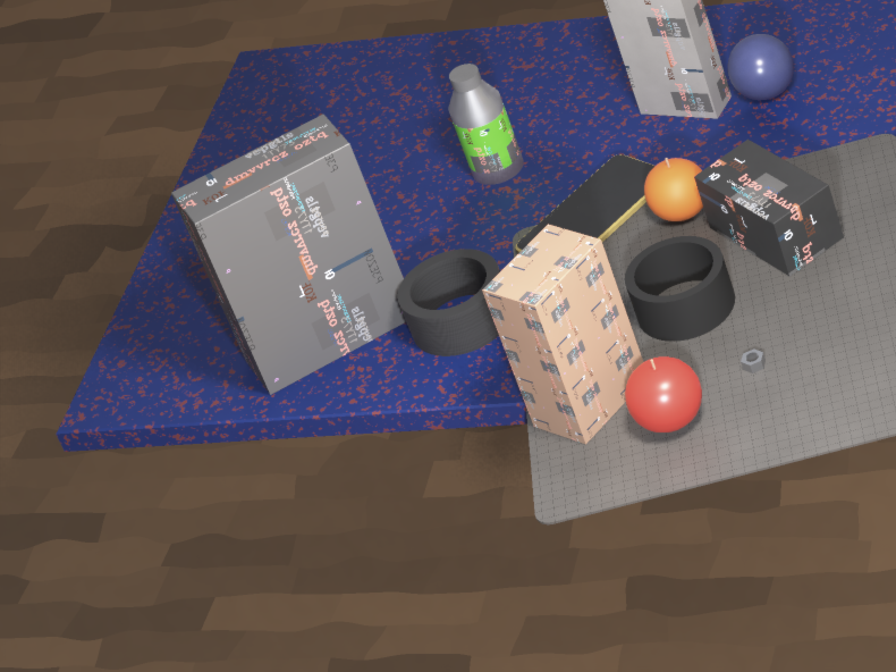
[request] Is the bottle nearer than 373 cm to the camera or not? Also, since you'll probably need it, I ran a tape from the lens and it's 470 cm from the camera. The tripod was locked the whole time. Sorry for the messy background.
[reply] No.
